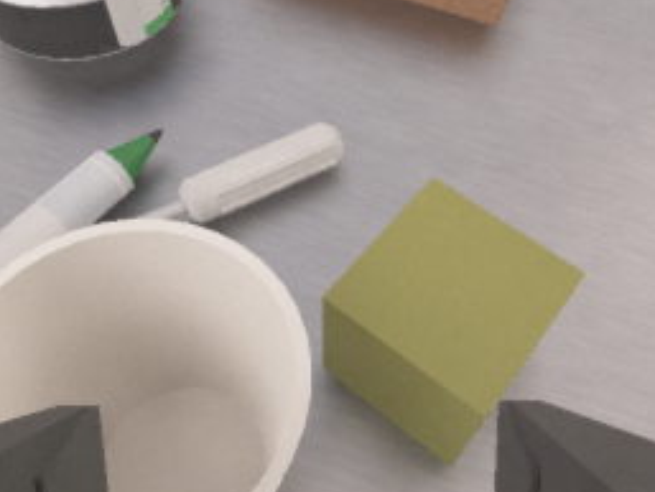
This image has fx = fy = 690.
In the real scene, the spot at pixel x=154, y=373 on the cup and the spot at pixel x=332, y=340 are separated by 5 centimetres, point to point.
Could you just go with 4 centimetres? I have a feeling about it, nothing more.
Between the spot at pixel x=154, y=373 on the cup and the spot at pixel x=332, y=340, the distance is 5 centimetres.
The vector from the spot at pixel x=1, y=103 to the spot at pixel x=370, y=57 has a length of 15 centimetres.
